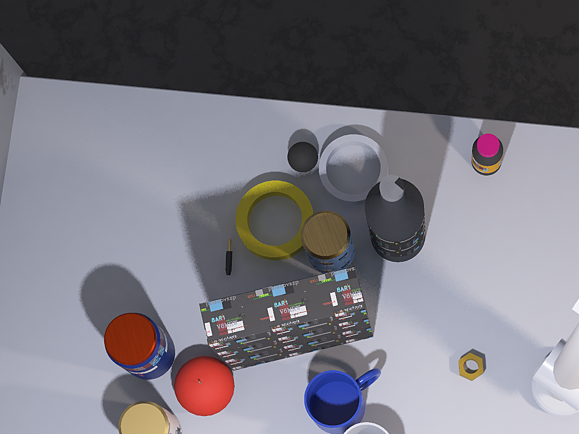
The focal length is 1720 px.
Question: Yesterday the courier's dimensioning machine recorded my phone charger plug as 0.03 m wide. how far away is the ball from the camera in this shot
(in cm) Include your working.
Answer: Real span ~ 4.1 cm
Edge pixels: (287, 157), (317, 157)
Apparent span = 317 - 287 = 30 px
Depth = focal length * real span / apparent span = 1720 * 4.1 / 30 = 235.1 cm
